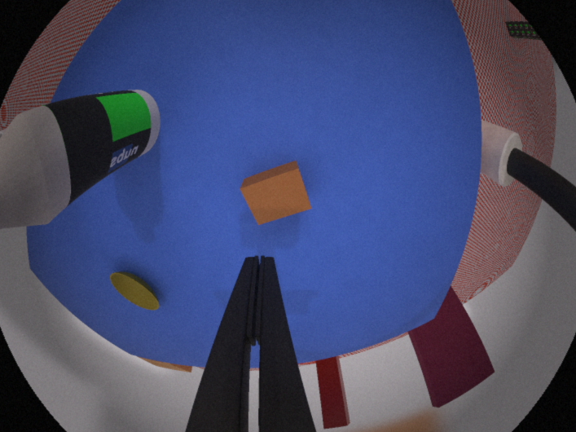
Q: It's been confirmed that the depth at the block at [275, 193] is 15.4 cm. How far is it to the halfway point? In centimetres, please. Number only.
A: 7.7
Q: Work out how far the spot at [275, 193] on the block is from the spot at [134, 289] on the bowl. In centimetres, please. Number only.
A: 33.7
